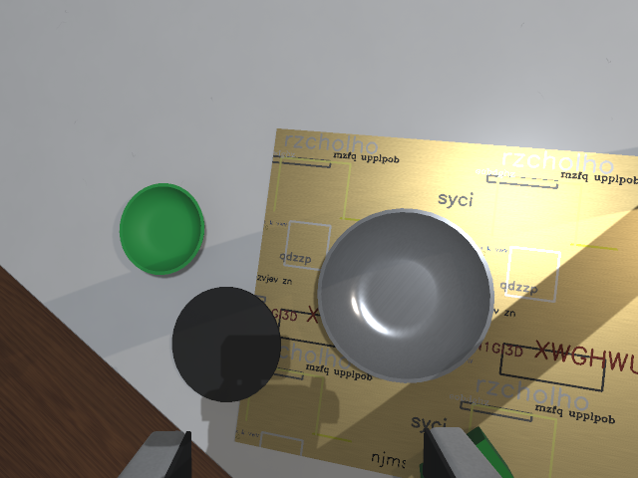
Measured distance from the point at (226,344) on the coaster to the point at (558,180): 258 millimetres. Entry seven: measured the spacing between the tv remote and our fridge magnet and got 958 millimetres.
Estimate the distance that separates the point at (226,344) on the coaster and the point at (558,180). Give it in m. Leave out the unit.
0.258
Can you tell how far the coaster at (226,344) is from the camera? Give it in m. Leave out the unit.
0.33
